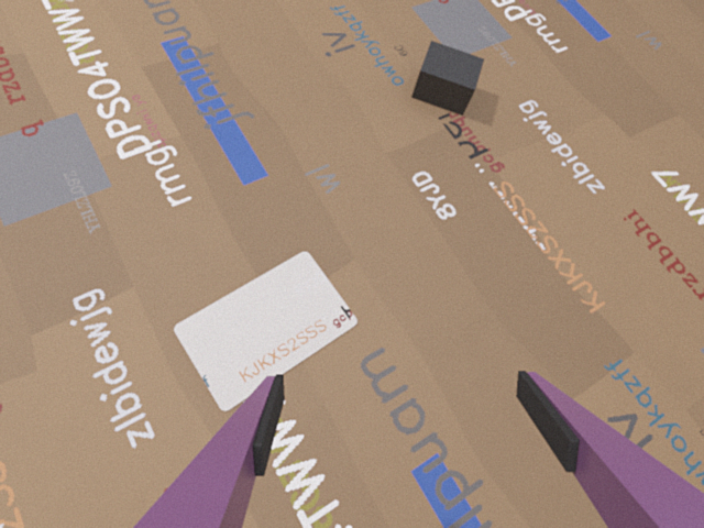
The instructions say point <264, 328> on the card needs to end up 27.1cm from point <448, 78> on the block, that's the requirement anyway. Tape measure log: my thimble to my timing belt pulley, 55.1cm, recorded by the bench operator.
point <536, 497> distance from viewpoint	24cm.
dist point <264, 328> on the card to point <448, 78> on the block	20.6cm.
